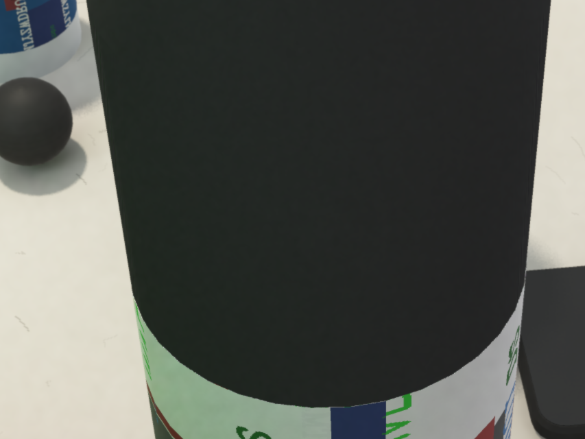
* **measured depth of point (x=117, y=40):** 11.2 inches
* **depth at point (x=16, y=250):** 22.8 inches
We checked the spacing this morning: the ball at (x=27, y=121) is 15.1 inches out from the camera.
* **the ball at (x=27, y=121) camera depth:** 15.1 inches
